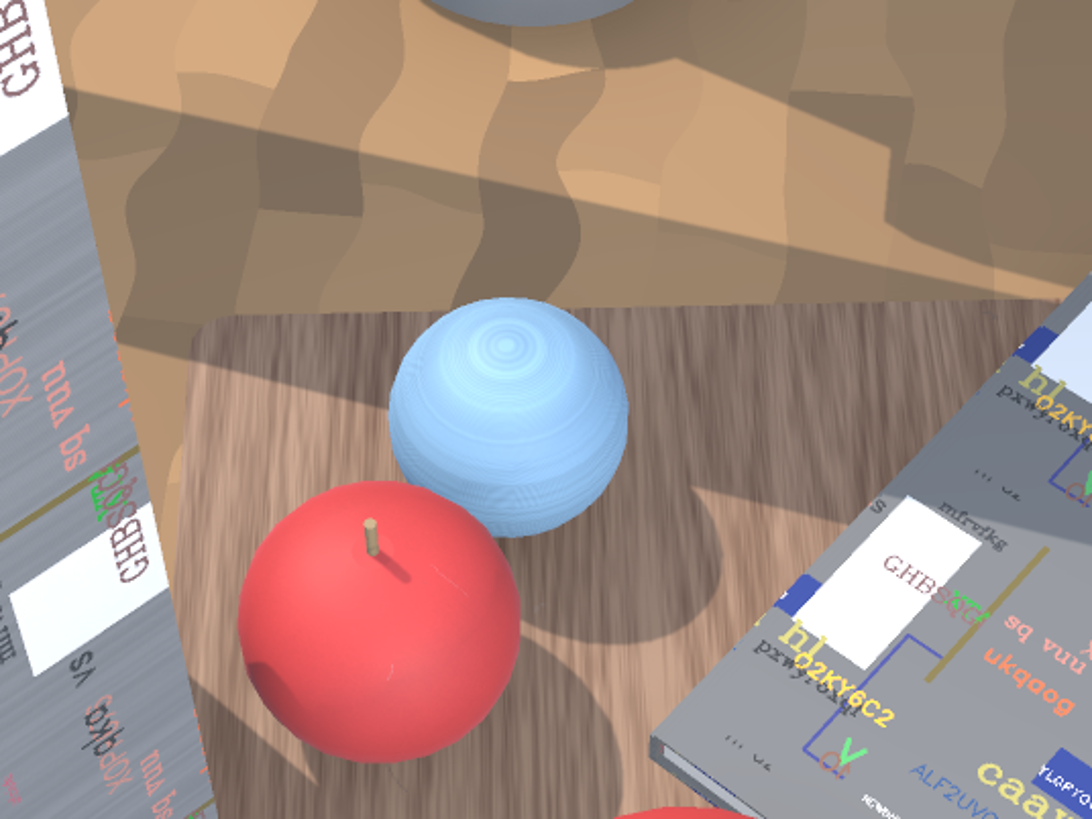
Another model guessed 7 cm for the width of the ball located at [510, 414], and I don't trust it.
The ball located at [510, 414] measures 5 cm across.
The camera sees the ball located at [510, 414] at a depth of 57 cm.
